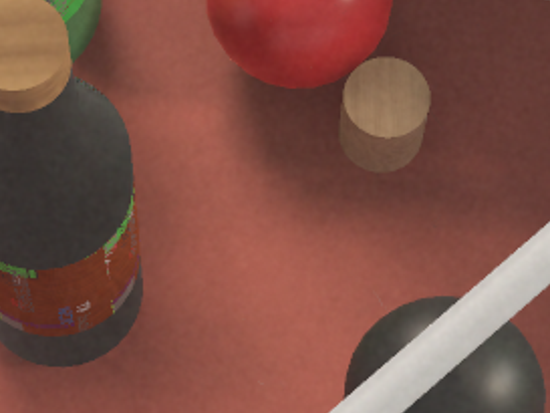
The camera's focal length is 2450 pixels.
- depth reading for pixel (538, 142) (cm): 93
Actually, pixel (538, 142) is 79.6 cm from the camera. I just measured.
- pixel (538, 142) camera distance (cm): 79.6
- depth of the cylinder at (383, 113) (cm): 76.4
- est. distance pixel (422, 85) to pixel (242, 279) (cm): 8.3
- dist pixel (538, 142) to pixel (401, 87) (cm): 5.6
